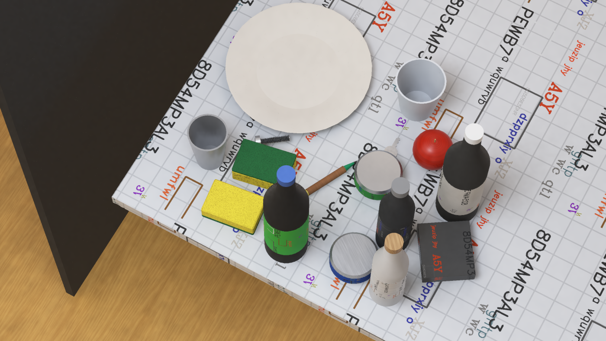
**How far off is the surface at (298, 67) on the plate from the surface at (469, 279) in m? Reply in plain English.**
A string stretched from the surface at (298, 67) on the plate to the surface at (469, 279) would measure 0.5 m.

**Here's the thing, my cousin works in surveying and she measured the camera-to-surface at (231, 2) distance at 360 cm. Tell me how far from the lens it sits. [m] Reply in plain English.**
The camera sees the surface at (231, 2) at a depth of 3.6 m.

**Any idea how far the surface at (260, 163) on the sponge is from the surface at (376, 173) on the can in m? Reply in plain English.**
The segment joining the surface at (260, 163) on the sponge and the surface at (376, 173) on the can has a length of 0.2 m.

